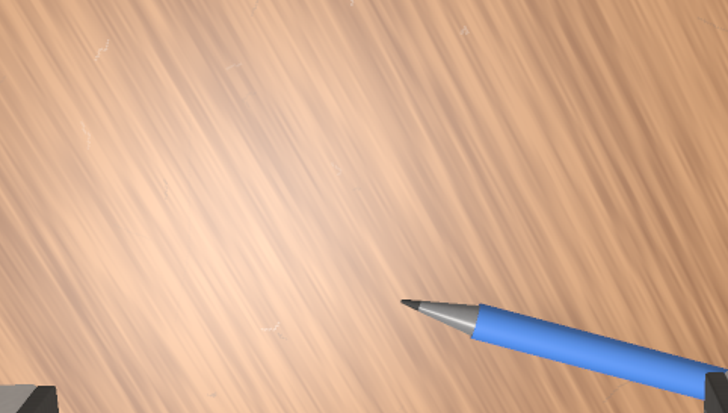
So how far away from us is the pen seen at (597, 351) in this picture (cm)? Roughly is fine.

25 cm

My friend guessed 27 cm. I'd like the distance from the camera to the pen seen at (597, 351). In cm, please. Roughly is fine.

25 cm

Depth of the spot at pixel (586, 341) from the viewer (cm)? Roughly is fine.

25 cm

